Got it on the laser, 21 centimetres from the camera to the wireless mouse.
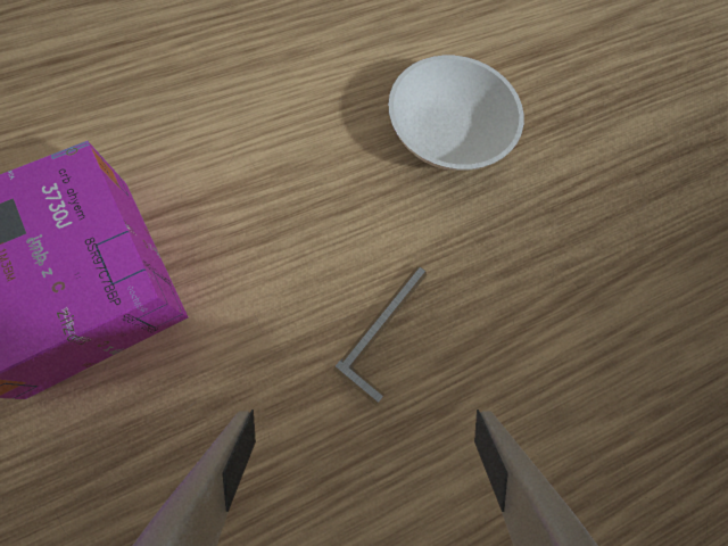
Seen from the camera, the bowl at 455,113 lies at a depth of 29 centimetres.
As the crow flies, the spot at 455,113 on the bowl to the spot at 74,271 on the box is 24 centimetres.
